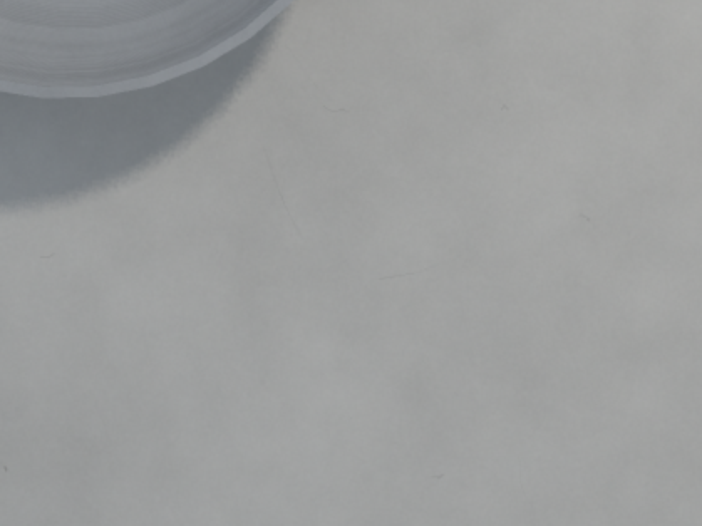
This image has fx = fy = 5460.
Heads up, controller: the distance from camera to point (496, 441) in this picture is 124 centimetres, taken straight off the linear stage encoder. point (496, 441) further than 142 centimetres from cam no
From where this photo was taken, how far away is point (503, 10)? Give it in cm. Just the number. 124
